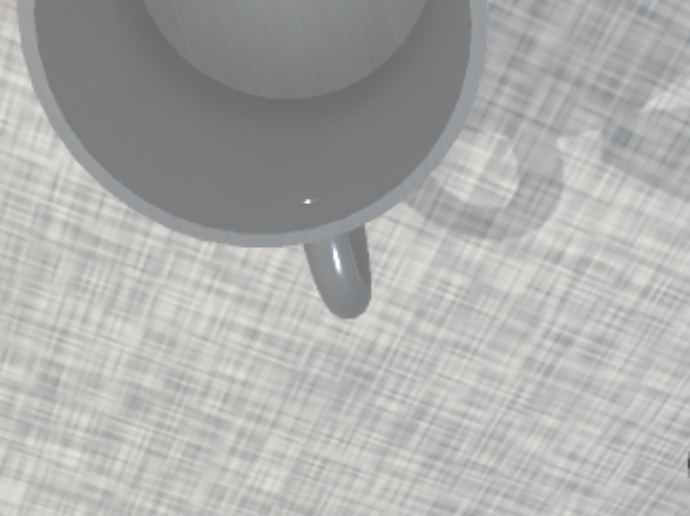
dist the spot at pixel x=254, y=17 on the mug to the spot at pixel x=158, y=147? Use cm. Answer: about 6.7 cm
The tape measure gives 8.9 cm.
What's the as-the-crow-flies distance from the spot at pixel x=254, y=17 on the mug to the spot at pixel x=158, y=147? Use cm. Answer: 8.9 cm
